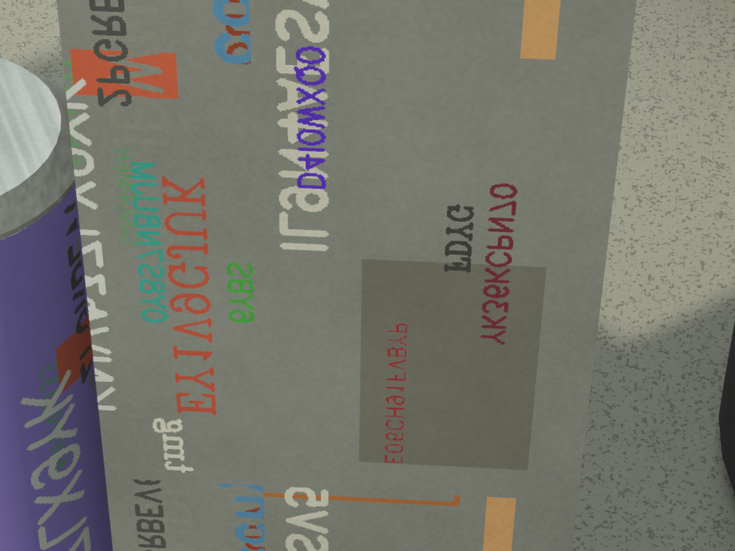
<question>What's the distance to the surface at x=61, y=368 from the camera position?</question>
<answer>The camera is separated from the surface at x=61, y=368 by 35.2cm.</answer>
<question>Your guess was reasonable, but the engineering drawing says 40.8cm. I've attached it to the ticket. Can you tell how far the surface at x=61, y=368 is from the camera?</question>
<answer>The surface at x=61, y=368 sits 40.8cm from the camera.</answer>
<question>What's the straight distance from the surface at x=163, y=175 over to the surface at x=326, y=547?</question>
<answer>The direct distance between the surface at x=163, y=175 and the surface at x=326, y=547 works out to 9cm.</answer>
